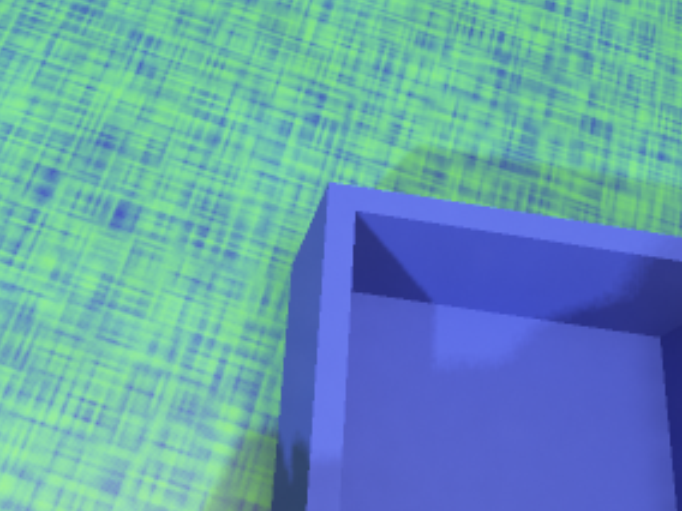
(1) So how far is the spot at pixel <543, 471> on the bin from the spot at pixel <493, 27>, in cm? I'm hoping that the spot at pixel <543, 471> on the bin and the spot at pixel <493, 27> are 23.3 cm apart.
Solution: around 17.3 cm
